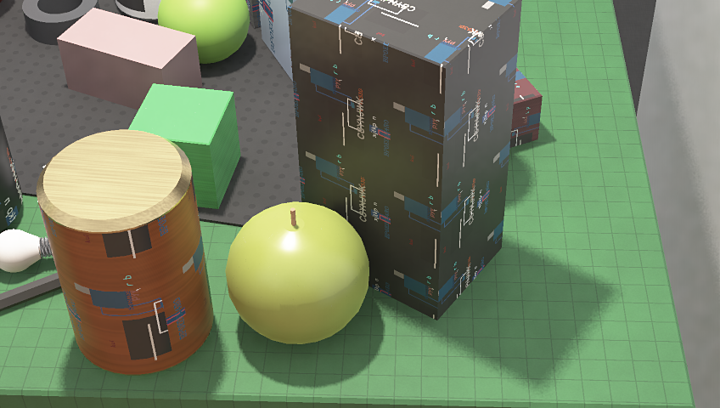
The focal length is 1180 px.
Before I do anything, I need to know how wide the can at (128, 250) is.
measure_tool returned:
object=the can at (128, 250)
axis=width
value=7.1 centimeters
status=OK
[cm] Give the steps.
Real size = 7.1 cm (given)
Answer: 7.1 cm
